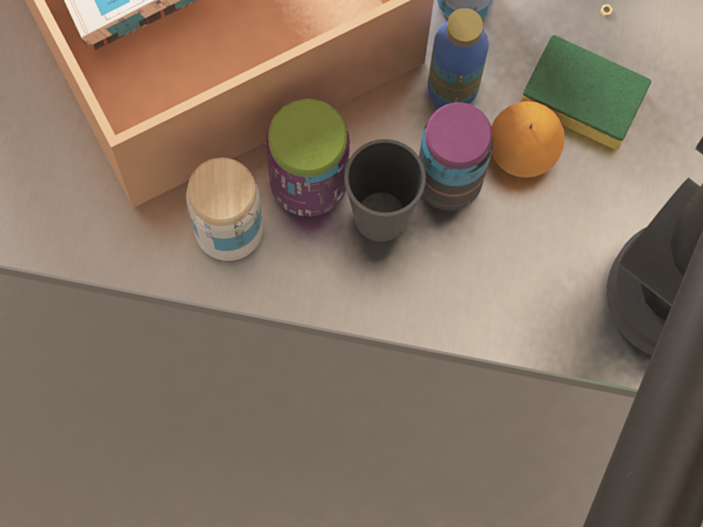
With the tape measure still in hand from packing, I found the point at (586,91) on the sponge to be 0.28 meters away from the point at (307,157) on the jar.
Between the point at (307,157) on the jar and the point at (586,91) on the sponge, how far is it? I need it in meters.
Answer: 0.28 meters
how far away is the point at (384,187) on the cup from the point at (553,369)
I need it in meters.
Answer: approx. 0.22 meters
